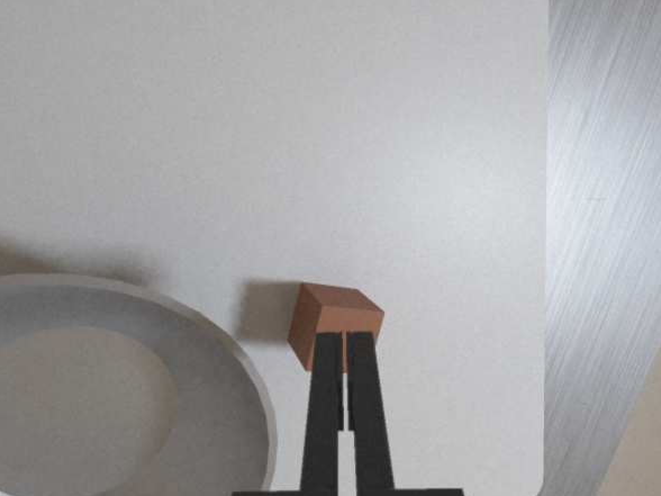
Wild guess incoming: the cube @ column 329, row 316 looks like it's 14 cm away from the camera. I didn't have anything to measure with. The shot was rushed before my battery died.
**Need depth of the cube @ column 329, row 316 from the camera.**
The z-distance from the camera to the cube @ column 329, row 316 is 16.4 cm.

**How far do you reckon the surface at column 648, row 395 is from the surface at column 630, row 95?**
Going straight from the surface at column 648, row 395 to the surface at column 630, row 95 covers 173.7 cm.

